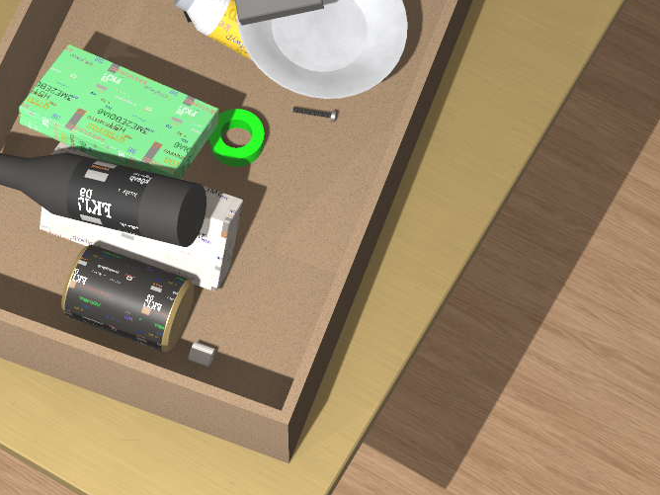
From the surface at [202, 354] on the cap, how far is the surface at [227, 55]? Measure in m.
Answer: 0.33 m
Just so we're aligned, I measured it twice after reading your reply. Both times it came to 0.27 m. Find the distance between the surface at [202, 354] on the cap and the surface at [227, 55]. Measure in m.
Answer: 0.27 m
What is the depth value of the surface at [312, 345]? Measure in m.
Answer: 1.46 m
